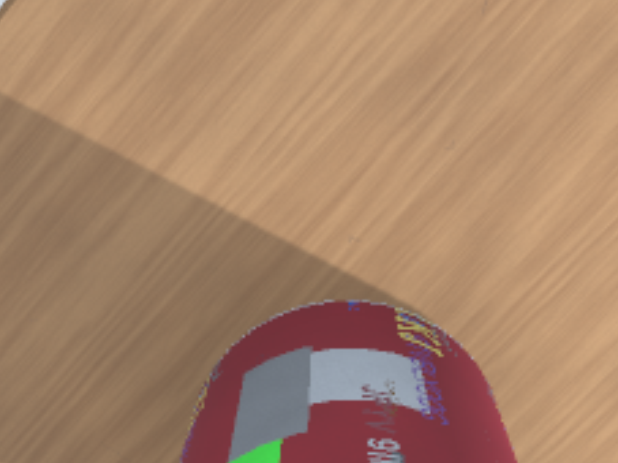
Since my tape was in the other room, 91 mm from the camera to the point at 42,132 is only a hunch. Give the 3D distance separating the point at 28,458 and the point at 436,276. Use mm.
approx. 108 mm
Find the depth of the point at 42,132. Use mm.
approx. 225 mm
